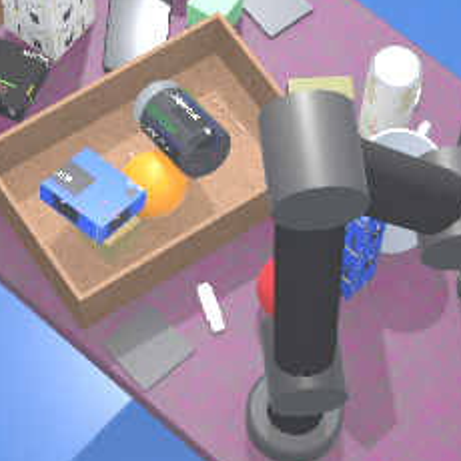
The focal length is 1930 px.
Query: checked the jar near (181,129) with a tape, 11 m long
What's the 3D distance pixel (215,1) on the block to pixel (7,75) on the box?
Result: Just about 24 centimetres.
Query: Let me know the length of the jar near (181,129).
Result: 11 m can't be right. It looks like about 11 centimetres.
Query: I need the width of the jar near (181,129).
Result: roughly 6 centimetres
